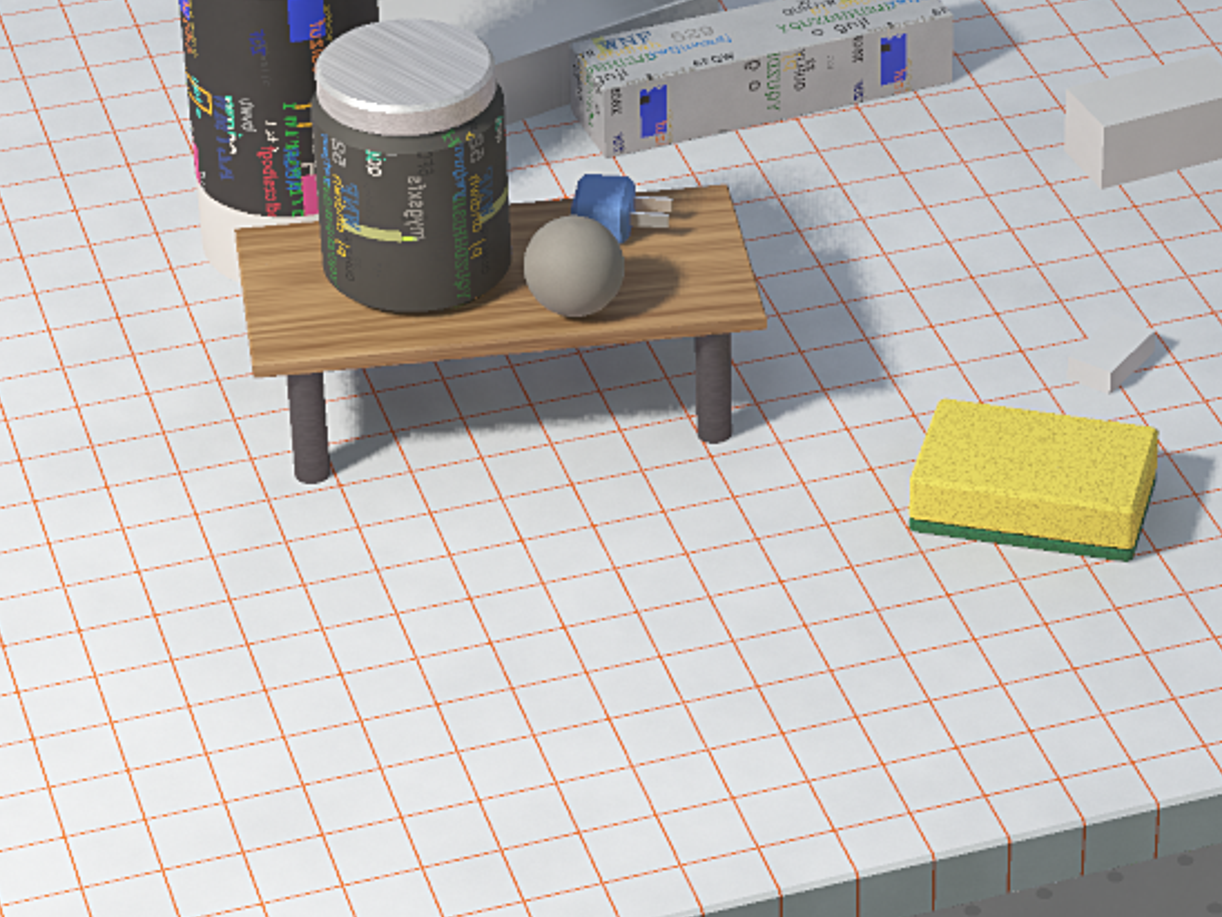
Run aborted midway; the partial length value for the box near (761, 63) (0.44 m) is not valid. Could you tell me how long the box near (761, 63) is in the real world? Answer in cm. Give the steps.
Depth ≈ 213.6 cm
Endpoints: (572, 104), (954, 21)
Size in the image = √((954 - 572)² + (104 - 21)²) = 391 px
Focal length ≈ 4430 px
Actual size = depth × size in the image / focal length = 213.6 × 391 / 4430 = 18.9 cm
